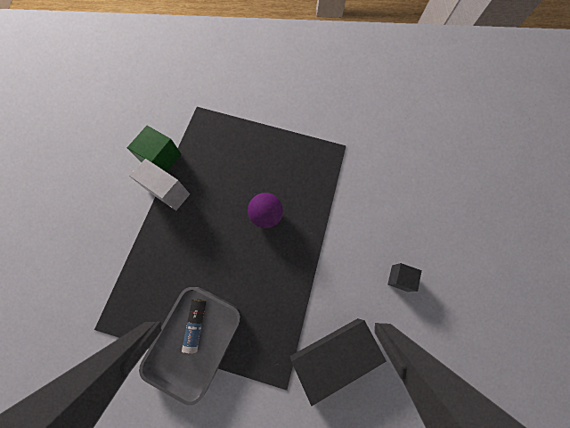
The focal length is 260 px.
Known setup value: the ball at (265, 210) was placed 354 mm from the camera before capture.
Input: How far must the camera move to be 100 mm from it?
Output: 254 mm
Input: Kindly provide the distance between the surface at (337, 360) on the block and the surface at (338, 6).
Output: about 1575 mm
